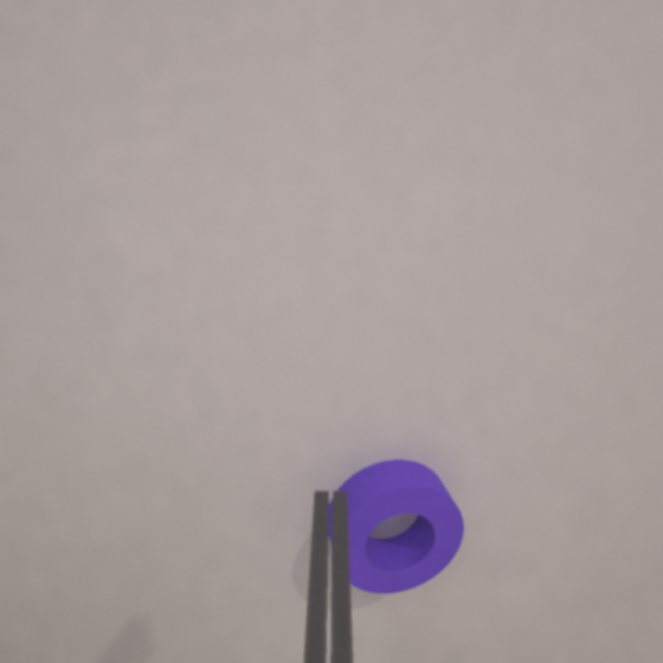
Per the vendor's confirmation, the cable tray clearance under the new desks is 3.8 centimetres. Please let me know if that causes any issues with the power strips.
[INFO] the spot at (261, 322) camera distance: 17.5 centimetres
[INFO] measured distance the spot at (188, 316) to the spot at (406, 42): 11.8 centimetres
